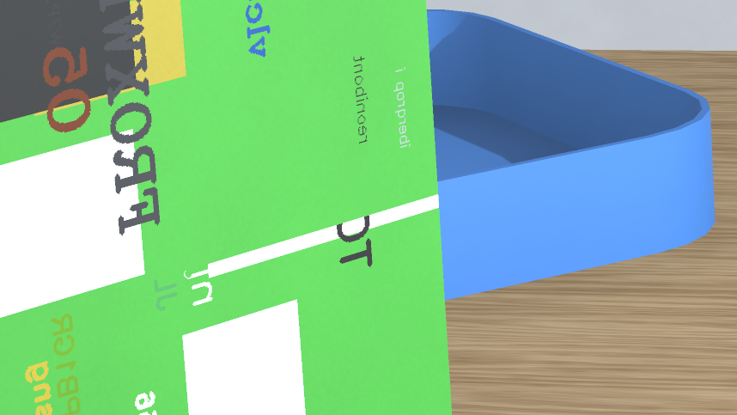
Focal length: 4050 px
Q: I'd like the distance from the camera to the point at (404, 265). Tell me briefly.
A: 0.667 m from the camera.
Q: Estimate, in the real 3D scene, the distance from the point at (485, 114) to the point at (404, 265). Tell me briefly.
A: Close to 0.703 m.
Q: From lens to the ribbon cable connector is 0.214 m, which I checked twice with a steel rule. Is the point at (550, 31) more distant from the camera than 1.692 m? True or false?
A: True.
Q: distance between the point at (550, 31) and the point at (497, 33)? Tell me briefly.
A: Approximately 1.104 m.
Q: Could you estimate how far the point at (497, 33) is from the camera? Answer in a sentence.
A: The point at (497, 33) sits about 1.355 m away.
